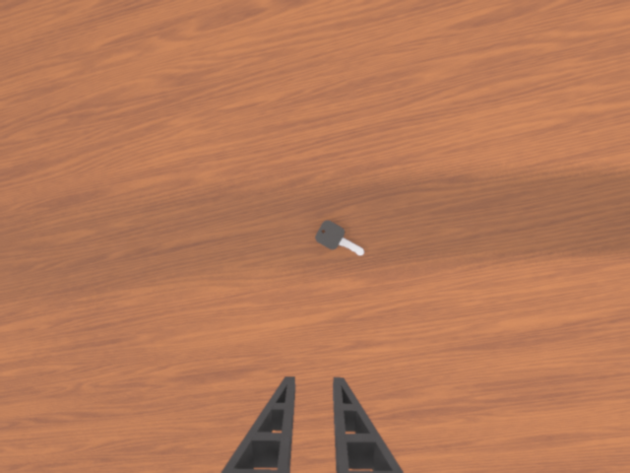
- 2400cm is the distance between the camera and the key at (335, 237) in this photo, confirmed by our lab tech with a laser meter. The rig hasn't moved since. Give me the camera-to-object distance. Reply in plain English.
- About 37.4cm, going by the photo. Is 2400cm a typo?
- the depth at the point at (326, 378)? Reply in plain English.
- I'd estimate 40.4cm.
